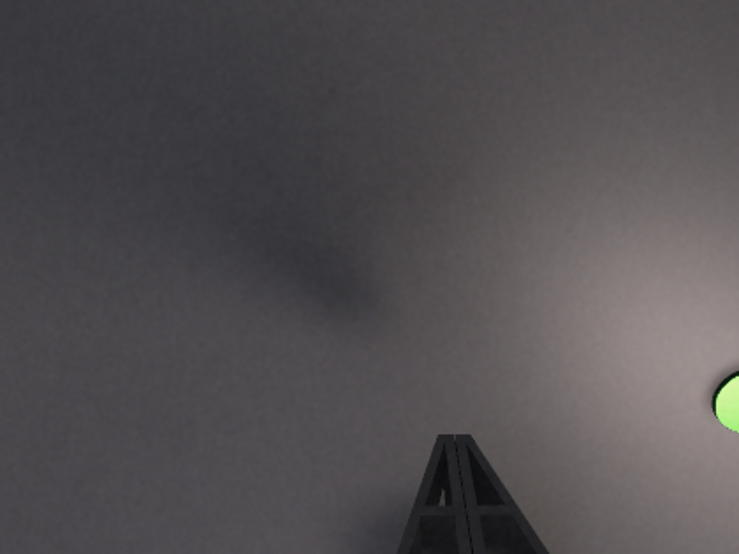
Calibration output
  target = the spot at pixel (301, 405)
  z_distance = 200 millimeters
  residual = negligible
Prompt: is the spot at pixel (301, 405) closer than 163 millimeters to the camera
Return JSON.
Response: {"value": false}

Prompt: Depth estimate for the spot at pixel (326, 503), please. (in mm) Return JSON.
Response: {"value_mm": 216}

